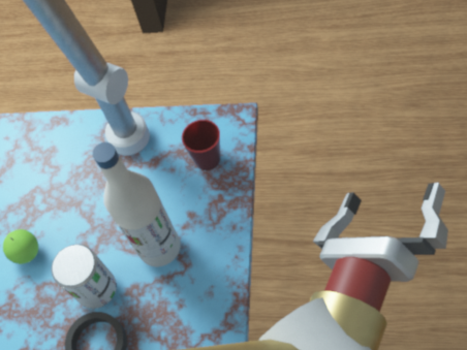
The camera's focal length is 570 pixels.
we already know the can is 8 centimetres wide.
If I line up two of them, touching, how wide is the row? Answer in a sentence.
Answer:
It works out to 16 centimetres.
